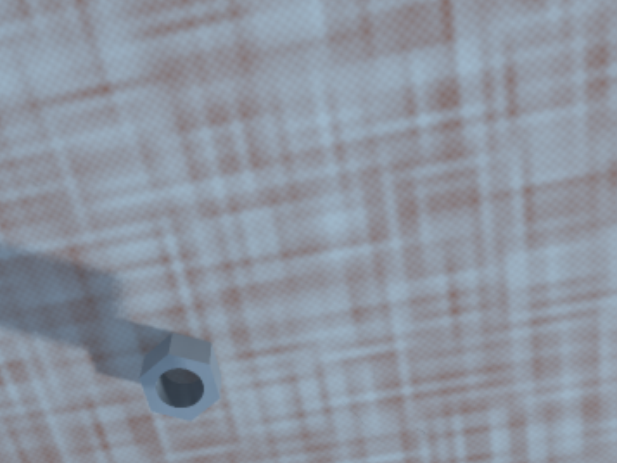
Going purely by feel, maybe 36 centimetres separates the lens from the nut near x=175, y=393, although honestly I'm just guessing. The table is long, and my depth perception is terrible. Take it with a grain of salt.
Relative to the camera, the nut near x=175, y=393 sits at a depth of 17.1 centimetres.
